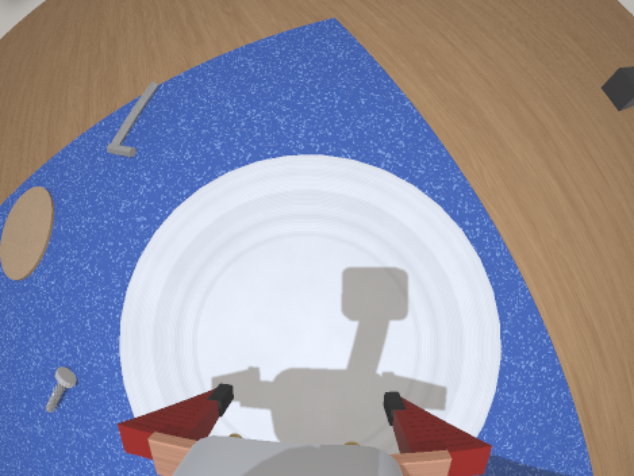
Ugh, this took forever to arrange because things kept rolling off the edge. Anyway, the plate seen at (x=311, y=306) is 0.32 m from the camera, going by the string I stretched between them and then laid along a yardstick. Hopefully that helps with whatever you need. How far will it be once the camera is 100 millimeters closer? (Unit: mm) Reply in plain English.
It works out to 220 millimeters.

